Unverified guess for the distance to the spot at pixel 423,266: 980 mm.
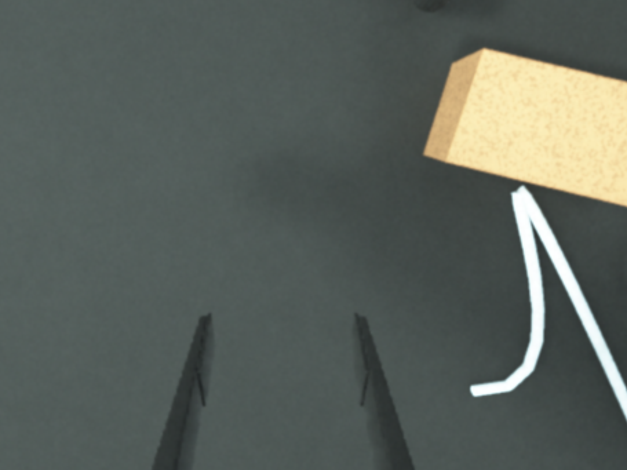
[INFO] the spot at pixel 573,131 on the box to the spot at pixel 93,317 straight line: 293 mm
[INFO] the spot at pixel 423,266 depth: 275 mm
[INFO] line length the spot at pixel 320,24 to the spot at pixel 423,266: 150 mm
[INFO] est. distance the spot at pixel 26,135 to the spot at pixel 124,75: 74 mm
